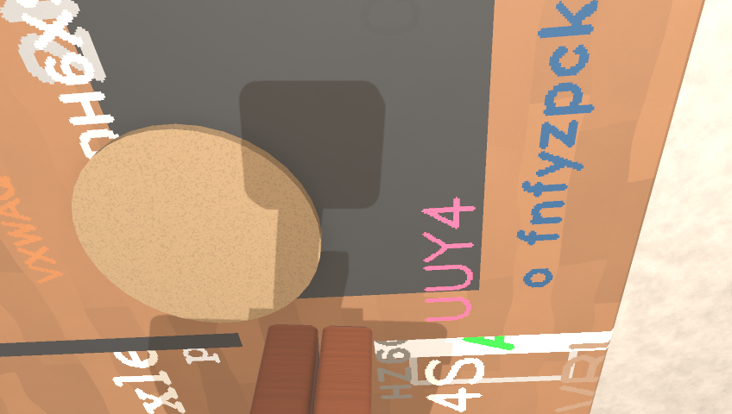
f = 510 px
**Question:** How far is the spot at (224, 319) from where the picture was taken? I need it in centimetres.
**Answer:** 23.2cm

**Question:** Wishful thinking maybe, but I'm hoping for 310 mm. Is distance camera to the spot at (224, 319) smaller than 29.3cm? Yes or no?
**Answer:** yes

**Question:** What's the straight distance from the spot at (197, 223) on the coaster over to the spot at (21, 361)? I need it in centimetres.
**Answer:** 14.2cm

